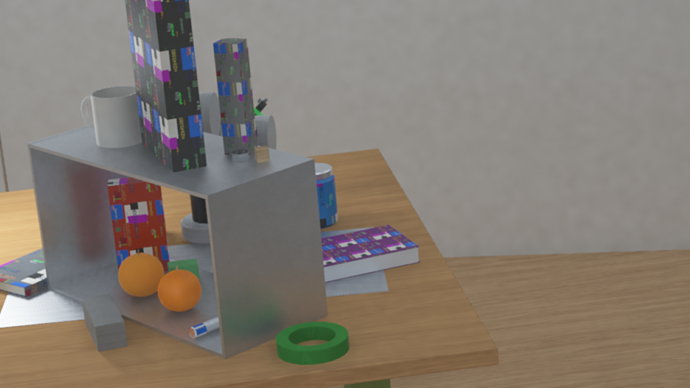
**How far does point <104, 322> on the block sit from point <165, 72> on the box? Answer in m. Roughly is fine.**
roughly 0.4 m

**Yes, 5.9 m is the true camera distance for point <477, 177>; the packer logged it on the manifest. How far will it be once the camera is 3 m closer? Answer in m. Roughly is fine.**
2.9 m

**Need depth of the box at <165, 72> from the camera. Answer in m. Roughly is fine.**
roughly 2.8 m

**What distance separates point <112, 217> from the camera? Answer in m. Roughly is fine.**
roughly 3.1 m

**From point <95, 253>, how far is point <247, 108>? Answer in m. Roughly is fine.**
roughly 0.5 m

